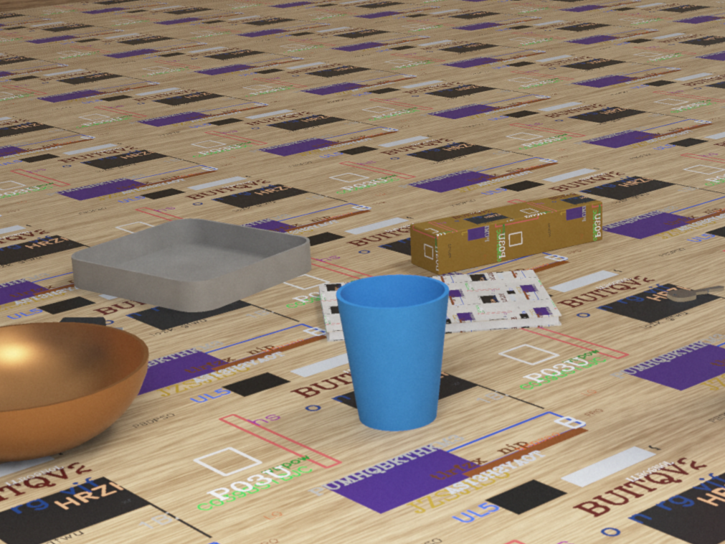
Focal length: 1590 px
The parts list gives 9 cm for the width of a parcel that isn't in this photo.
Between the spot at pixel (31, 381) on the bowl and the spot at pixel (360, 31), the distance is 187.7 cm.
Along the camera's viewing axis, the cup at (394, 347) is 108.1 cm out.
